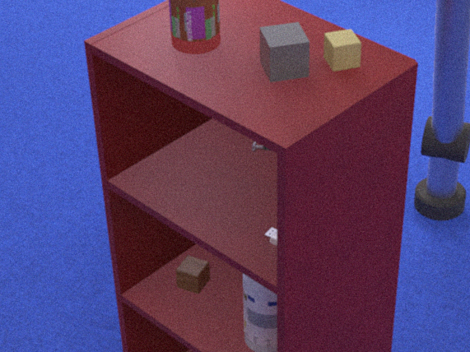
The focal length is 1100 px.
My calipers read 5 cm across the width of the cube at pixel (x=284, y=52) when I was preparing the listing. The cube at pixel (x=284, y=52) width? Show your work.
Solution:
Real span = 5.0 cm (from the question)
So the width is 5.0 cm.
